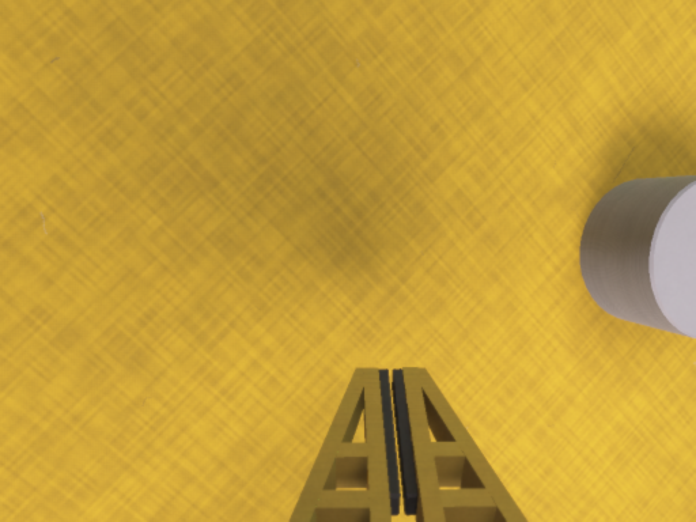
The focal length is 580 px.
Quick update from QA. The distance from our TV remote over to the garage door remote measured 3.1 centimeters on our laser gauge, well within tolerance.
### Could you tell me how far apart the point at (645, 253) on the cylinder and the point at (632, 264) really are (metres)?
0.005

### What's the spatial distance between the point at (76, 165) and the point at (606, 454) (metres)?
0.17

